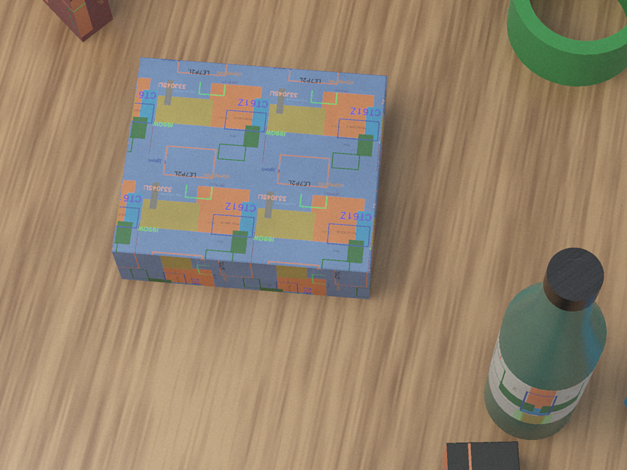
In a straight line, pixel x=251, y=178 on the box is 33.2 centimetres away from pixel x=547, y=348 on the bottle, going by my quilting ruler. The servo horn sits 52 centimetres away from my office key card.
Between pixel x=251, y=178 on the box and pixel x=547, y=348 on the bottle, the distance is 33.2 centimetres.
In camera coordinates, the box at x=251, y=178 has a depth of 140.2 centimetres.
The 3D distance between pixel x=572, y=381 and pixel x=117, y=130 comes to 50.2 centimetres.
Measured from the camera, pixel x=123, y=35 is 153.3 centimetres away.
